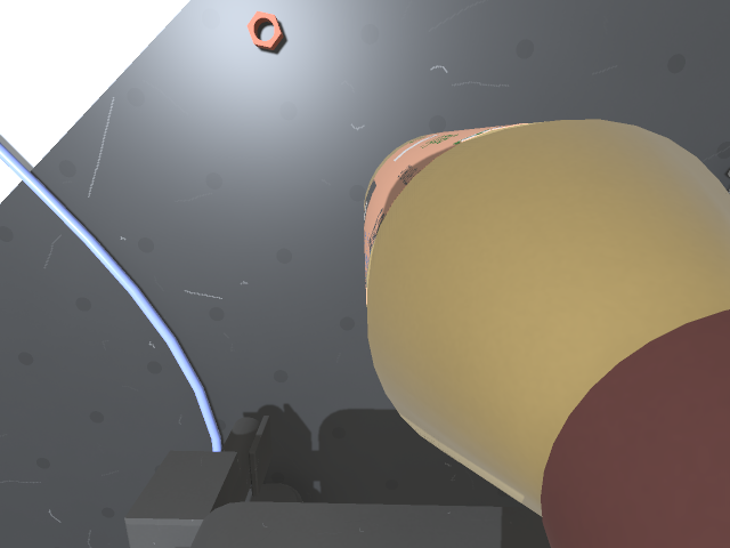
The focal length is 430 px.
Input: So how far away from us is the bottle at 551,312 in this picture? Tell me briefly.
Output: 3.9 centimetres or so.
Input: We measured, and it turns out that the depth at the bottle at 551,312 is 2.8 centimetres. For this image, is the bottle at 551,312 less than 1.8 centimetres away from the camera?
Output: No.
